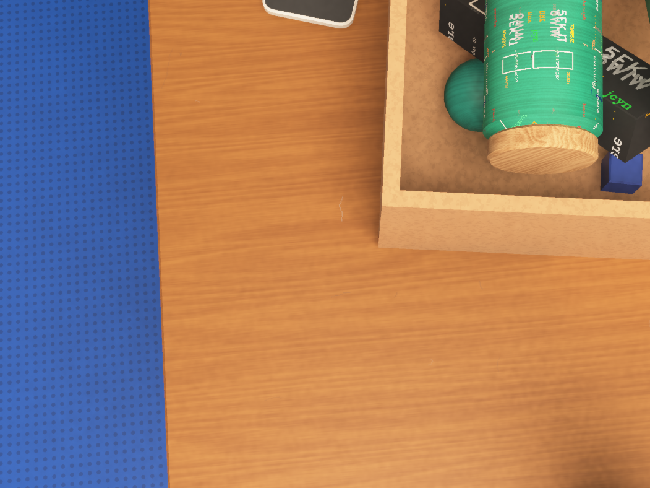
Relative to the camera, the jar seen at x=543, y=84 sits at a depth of 20.8 in.
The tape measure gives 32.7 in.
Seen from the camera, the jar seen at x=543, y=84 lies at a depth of 32.7 in.
